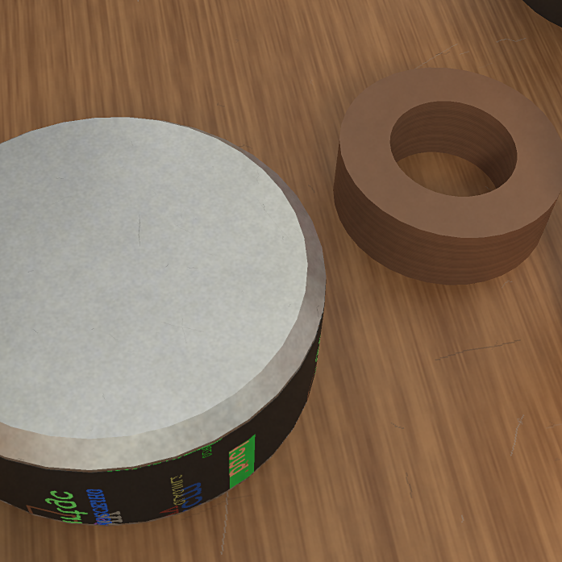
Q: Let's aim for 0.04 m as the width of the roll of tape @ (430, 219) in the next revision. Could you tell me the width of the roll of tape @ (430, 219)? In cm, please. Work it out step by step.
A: Depth: about 23.0 cm
Edge pixels: (337, 160), (559, 192)
Size in the image = sqrt((559 - 337)^2 + (192 - 160)^2) = 224 px
Focal length: about 950 px
Real size = depth * size in the image / focal length = 23.0 * 224 / 950 = 5.4 cm
